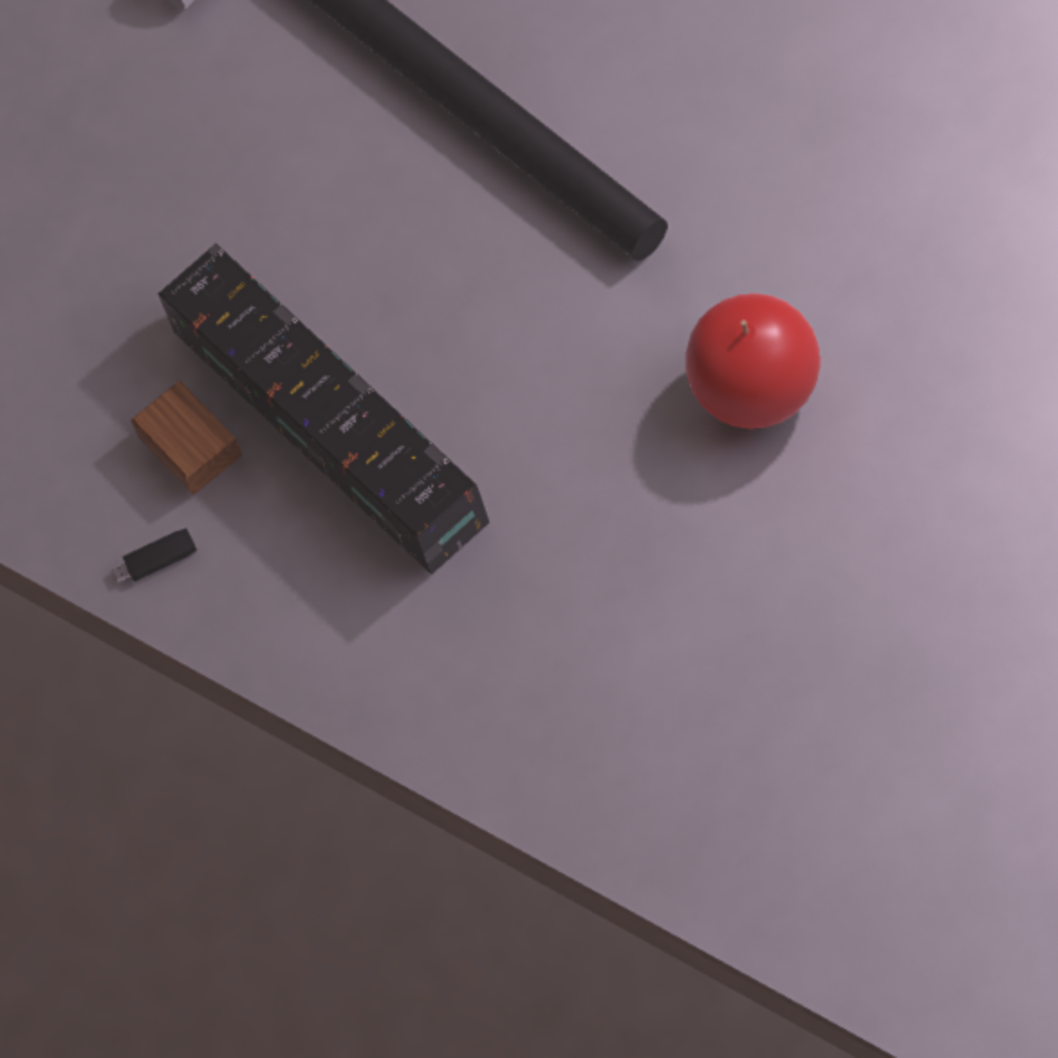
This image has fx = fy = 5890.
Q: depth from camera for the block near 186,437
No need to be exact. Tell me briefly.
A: Along the camera's viewing axis, the block near 186,437 is 284 centimetres out.
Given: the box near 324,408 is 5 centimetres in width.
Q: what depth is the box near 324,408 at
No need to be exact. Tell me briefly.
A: The range from the camera to the box near 324,408 is 307 centimetres.
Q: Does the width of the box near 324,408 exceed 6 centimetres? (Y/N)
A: N
